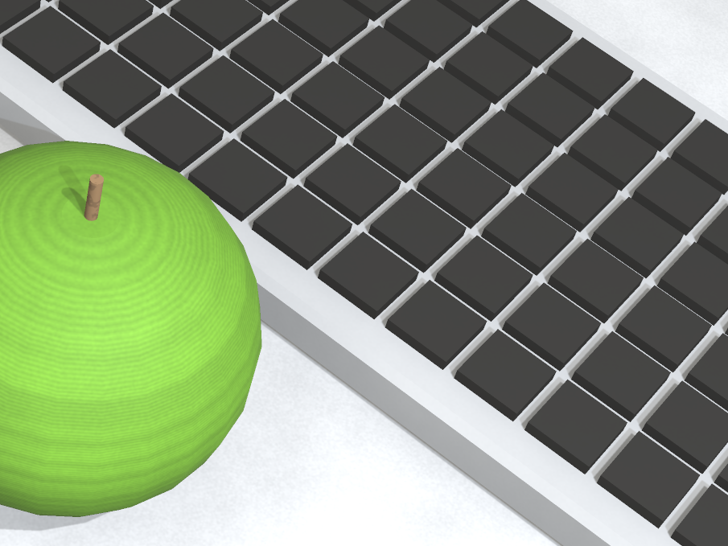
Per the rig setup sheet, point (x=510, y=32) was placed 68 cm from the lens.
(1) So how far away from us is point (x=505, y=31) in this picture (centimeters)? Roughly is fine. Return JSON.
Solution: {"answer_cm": 68}
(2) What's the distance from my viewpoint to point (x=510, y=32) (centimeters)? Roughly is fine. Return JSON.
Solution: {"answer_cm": 68}
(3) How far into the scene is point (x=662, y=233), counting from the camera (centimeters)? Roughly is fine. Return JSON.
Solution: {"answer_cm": 63}
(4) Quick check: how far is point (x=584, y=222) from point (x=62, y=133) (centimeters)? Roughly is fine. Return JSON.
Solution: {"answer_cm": 17}
